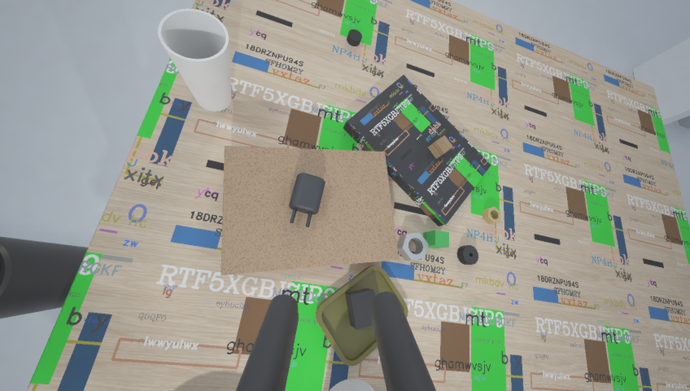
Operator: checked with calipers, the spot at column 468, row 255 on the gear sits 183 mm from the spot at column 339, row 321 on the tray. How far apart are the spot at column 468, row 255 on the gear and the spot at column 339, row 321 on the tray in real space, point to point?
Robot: 183 mm
